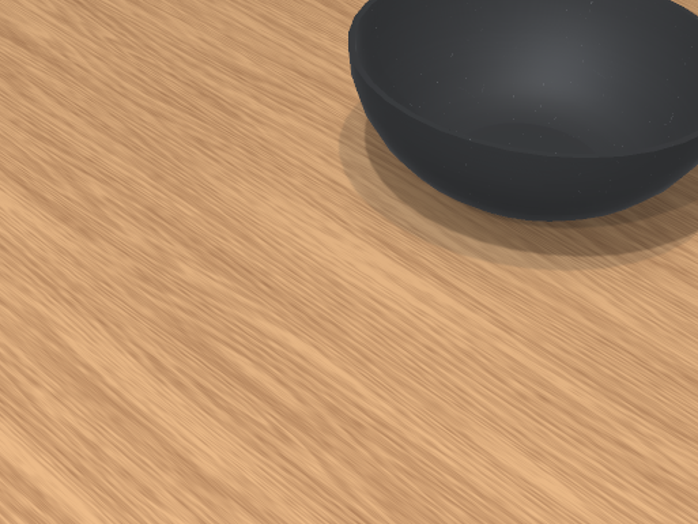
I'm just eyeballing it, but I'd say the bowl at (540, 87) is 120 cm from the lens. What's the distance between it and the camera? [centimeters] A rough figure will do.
It's about 75 cm away.

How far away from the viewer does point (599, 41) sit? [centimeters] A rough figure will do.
Its depth is about 74 cm.

